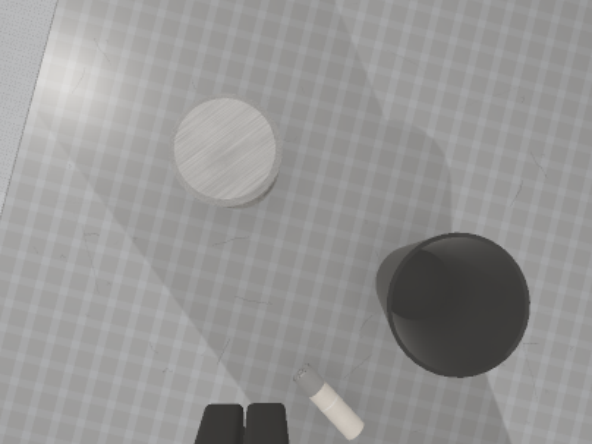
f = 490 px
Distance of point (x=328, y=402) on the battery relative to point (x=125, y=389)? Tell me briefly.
Estimated: 16.5 centimeters.
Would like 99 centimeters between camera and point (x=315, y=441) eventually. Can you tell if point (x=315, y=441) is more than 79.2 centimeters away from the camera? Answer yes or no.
No.
